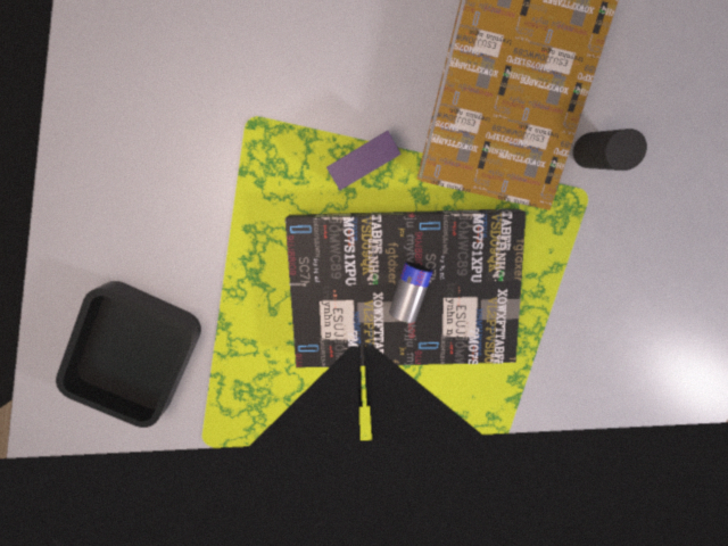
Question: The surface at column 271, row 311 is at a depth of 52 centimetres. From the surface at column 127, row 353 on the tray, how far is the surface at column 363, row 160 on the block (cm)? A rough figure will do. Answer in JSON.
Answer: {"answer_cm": 36}

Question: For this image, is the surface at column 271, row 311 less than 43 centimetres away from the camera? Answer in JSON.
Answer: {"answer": false}

